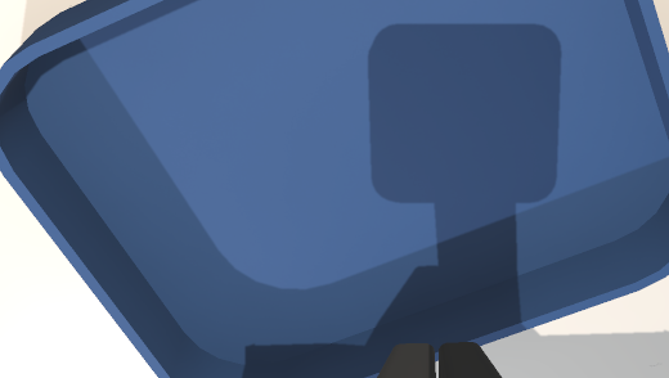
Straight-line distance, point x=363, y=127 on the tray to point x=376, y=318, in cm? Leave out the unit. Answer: 7.7
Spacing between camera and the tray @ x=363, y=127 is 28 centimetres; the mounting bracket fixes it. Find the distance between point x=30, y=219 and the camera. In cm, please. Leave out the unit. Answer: 30.6
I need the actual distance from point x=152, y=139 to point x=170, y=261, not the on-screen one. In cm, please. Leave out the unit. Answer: 4.9
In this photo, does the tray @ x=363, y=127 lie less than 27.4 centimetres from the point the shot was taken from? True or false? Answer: False
